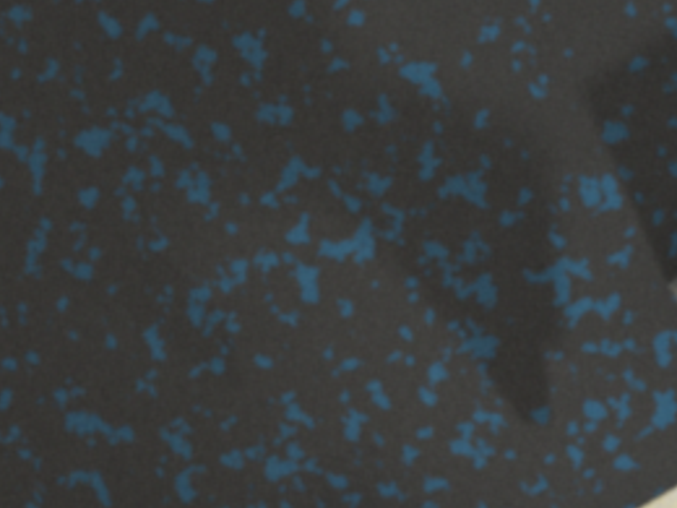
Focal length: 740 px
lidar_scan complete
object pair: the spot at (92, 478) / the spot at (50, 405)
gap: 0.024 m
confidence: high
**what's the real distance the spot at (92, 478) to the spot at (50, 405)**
0.024 m, going by the figure you gave.

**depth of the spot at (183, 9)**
0.208 m.

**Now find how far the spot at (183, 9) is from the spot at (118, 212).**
0.056 m

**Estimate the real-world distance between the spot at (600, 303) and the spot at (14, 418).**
0.169 m

